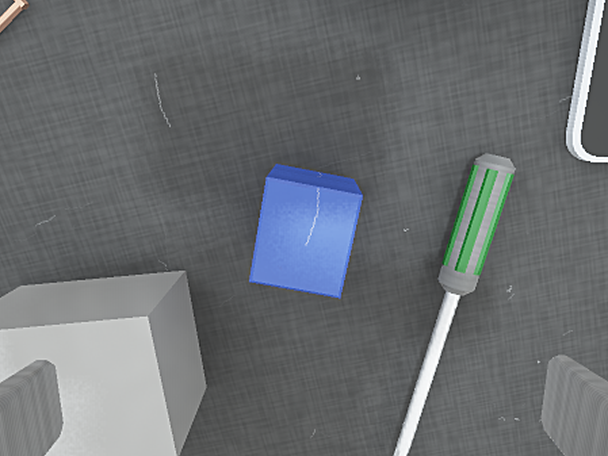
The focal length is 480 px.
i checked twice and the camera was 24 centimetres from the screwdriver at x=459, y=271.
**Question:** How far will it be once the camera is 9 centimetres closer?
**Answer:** 15 centimetres

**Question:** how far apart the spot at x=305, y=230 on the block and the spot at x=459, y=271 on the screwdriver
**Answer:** 8.9 centimetres

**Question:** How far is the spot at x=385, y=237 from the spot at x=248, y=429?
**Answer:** 14.3 centimetres

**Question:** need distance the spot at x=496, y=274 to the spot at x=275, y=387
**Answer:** 14.2 centimetres

